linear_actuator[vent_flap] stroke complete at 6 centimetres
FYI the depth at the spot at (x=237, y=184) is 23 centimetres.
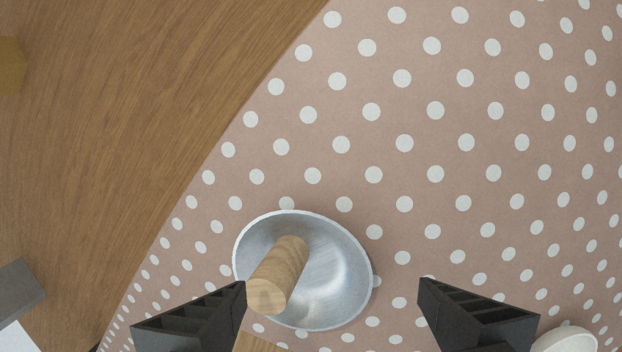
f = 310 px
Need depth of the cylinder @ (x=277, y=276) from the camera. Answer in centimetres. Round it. 18 centimetres
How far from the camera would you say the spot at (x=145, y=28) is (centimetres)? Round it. 86 centimetres
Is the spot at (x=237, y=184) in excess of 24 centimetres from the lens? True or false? false
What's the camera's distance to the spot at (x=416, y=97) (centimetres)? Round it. 19 centimetres
